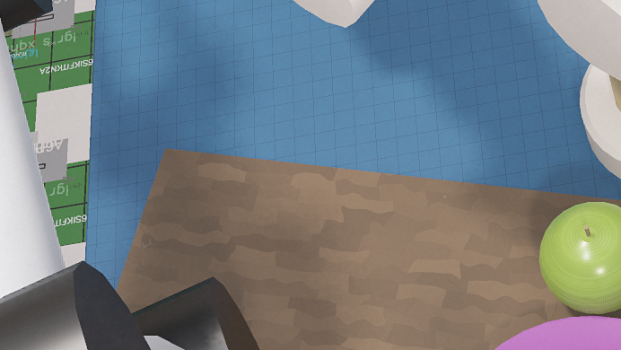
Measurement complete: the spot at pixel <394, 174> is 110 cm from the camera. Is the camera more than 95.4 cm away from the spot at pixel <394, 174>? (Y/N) Y.
